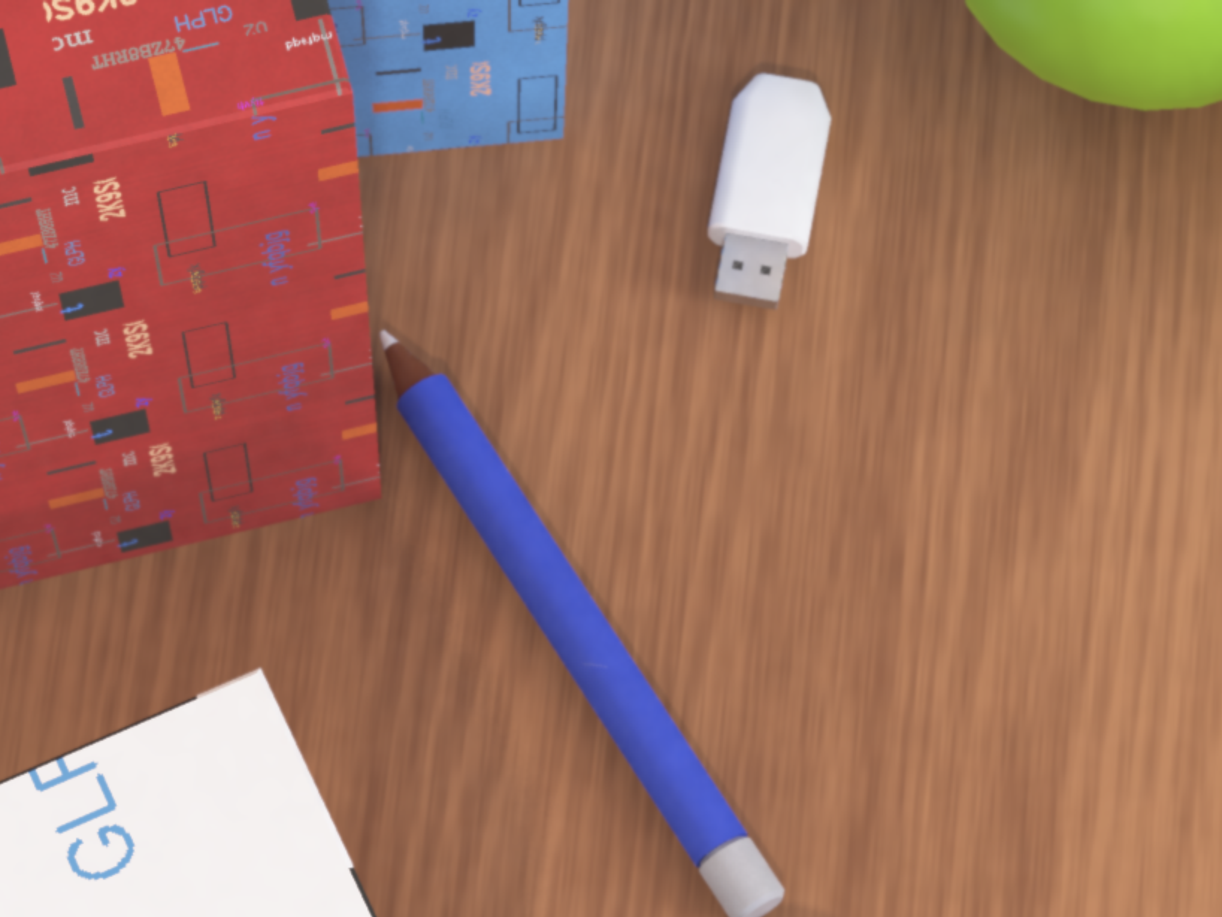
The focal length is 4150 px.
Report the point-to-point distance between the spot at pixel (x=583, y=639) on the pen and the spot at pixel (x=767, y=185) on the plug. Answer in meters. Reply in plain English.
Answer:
Straight line: 0.097 meters.
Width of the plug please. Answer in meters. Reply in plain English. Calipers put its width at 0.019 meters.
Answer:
0.019 meters wide.
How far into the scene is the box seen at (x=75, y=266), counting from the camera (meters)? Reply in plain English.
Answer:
The camera is 0.651 meters from the box seen at (x=75, y=266).
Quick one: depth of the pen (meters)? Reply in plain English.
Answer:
0.758 meters from the camera.
